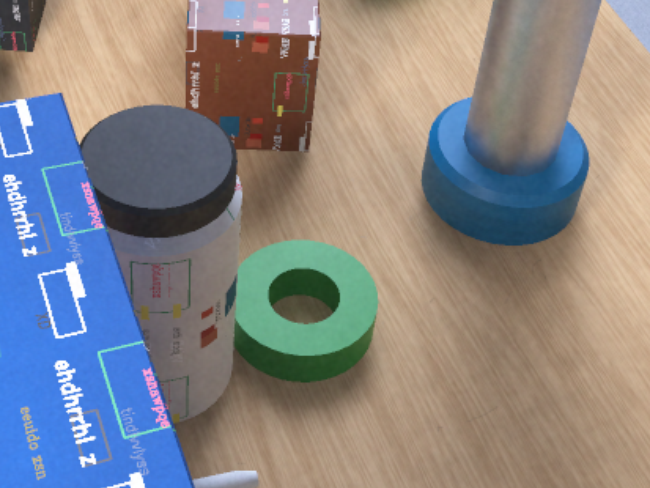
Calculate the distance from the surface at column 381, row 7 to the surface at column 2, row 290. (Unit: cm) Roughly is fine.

48 centimetres

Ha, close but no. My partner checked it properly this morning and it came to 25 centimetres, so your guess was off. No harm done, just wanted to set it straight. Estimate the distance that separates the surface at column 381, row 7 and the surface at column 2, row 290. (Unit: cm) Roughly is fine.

25 centimetres

